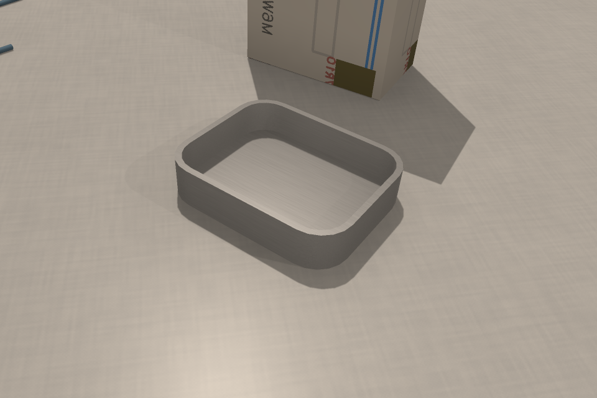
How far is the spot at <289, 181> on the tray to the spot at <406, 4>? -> 12.9 centimeters
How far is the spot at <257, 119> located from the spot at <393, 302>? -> 12.9 centimeters
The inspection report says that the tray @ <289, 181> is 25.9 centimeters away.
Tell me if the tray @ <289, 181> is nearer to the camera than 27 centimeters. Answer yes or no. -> Yes
